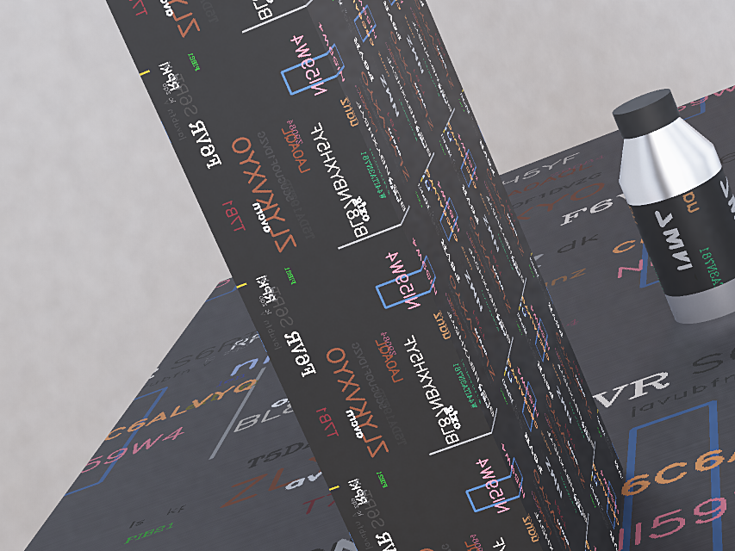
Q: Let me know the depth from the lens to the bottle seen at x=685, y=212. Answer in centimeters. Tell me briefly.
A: 98.2 centimetres.
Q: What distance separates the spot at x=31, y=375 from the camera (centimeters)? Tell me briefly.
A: 362.4 centimetres from the camera.
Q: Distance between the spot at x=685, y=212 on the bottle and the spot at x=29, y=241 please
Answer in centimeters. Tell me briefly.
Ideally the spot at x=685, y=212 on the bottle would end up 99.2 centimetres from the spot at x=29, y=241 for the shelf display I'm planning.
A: 278.2 centimetres
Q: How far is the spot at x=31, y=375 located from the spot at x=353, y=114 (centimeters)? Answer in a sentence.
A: It comes to 306.9 centimetres.
